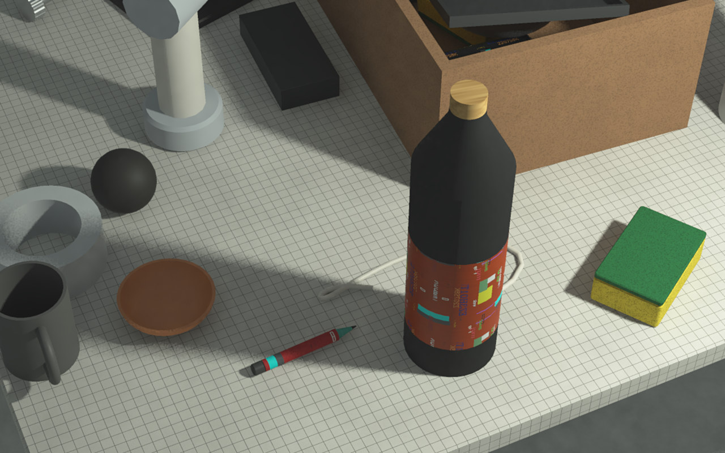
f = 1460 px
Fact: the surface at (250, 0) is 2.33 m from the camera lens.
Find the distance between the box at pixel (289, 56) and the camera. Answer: 2.18 m
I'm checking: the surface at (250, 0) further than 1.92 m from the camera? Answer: yes
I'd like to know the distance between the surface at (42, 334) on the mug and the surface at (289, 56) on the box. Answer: 0.65 m
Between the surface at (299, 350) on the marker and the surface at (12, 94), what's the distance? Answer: 0.67 m
